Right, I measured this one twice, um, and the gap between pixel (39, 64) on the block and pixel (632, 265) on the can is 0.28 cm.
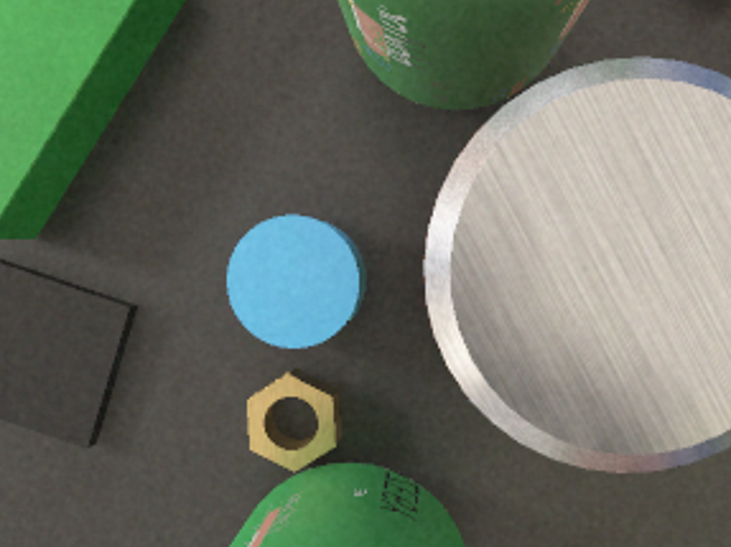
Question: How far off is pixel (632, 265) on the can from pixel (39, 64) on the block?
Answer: 0.28 cm can't be right. It looks like about 17.4 cm.

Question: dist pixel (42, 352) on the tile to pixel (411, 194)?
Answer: 12.2 cm or so.

